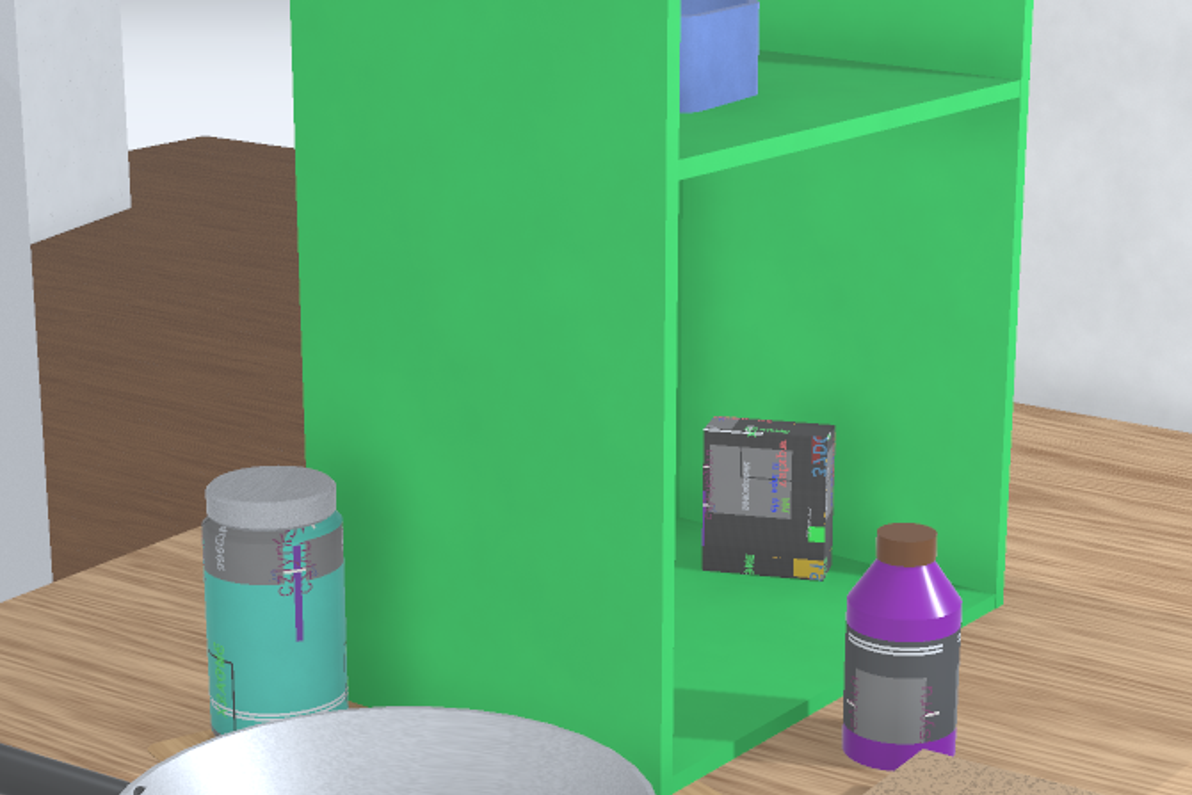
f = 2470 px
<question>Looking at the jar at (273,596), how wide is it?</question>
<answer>0.07m</answer>
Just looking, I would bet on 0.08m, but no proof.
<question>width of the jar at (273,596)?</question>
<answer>0.07m</answer>
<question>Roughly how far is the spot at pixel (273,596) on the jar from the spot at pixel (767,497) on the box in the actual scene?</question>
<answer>0.35m</answer>
